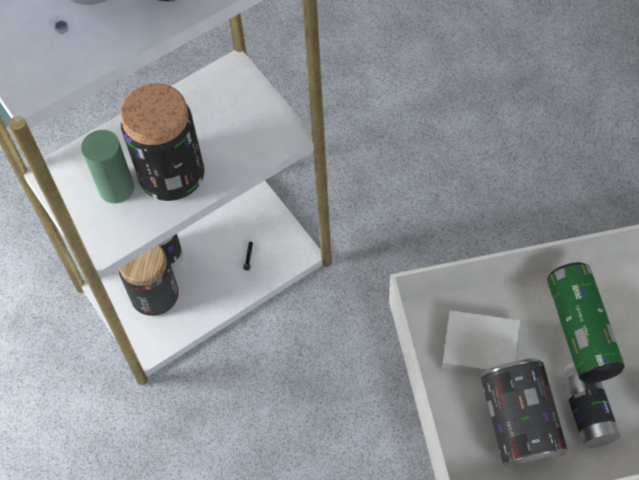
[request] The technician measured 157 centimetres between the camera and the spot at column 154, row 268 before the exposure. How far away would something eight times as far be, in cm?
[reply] 1256
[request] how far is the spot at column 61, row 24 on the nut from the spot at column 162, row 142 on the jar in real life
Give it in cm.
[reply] 21
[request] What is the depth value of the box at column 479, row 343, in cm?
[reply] 160.6
